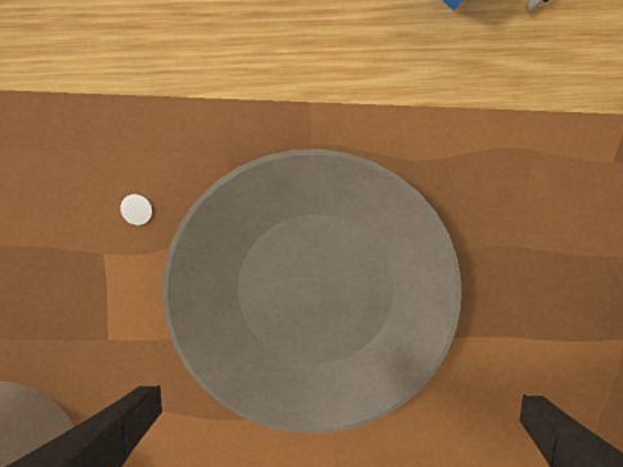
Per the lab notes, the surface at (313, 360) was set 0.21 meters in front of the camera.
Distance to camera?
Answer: 0.21 meters
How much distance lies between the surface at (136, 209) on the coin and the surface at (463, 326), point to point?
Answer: 0.18 meters
